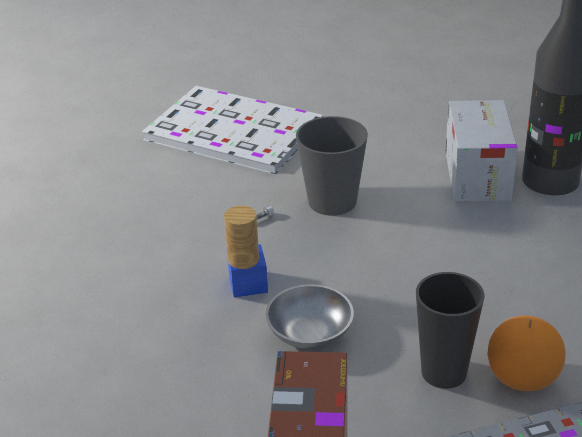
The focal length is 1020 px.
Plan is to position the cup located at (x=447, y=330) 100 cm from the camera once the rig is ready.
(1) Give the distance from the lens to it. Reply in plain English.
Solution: Estimated at 101.4 cm.
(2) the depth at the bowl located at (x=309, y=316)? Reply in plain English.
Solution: Its depth is about 116.6 cm.
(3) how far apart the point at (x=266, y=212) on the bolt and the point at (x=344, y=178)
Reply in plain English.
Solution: The distance is about 11.4 cm.
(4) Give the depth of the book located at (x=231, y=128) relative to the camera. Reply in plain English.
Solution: 148.5 cm, roughly.
